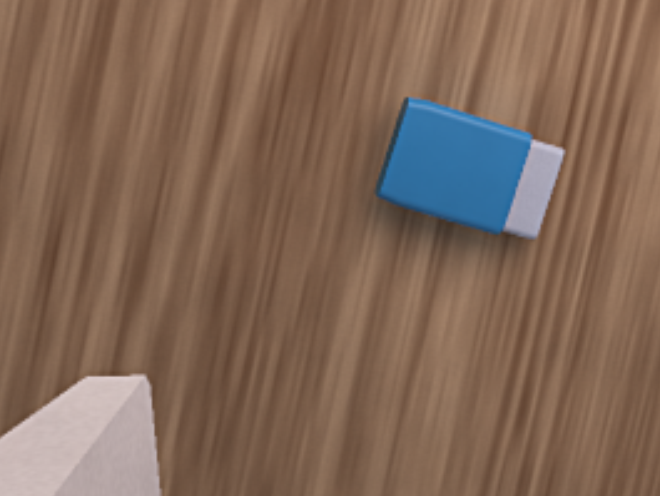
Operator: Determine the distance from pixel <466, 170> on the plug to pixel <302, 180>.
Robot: Approximately 4.9 centimeters.
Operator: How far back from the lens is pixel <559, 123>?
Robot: Approximately 35.2 centimeters.
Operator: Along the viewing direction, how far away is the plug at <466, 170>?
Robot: Approximately 34.1 centimeters.
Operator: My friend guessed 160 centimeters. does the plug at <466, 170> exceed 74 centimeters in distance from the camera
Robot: No.
